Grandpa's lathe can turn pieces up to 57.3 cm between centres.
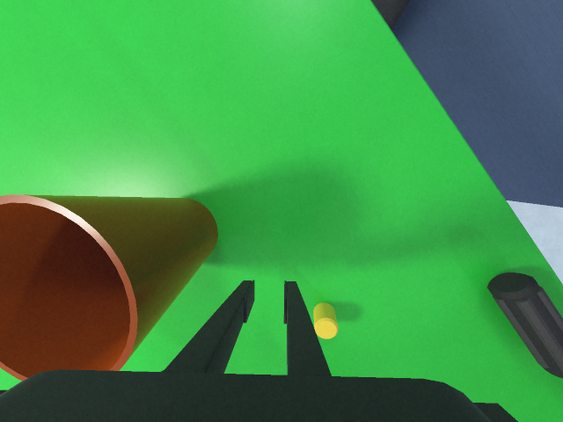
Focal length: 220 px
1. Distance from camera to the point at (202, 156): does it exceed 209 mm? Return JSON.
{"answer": false}
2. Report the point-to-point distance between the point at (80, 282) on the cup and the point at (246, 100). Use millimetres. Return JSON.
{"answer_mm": 164}
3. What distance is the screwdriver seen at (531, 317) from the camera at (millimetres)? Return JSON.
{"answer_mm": 144}
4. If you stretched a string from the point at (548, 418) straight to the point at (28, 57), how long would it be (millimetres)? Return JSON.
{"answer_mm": 534}
